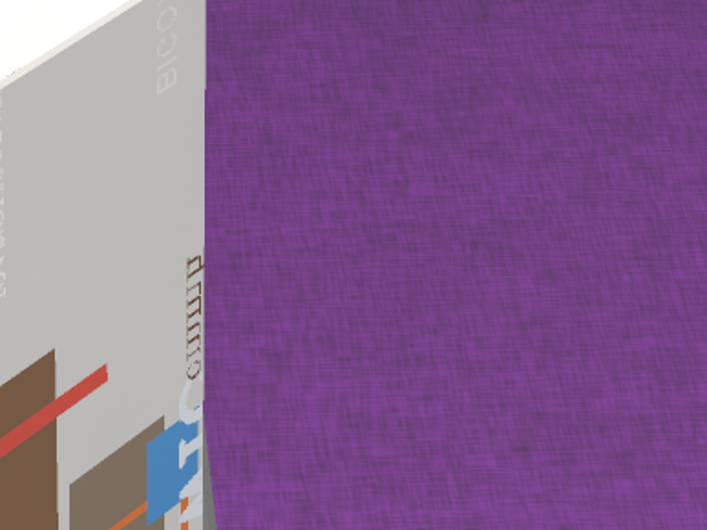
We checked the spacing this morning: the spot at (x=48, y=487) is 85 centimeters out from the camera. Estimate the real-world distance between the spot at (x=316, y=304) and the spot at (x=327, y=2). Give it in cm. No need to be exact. About 46 centimeters
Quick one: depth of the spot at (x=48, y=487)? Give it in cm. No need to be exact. 85 centimeters
